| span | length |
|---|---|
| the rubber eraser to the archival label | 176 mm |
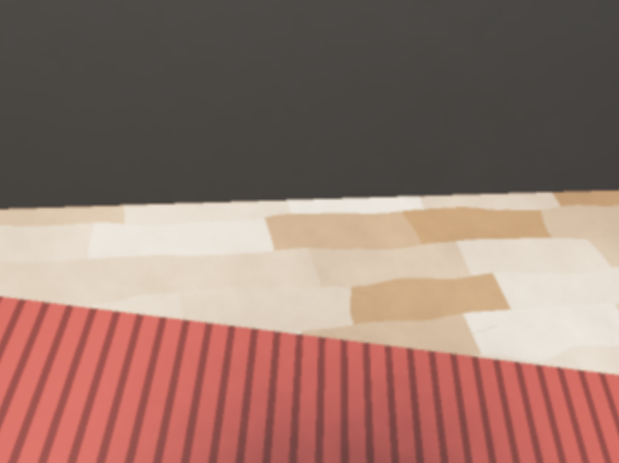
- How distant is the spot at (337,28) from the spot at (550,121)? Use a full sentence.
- A straight line from the spot at (550,121) to the spot at (337,28) would be 306 mm long.
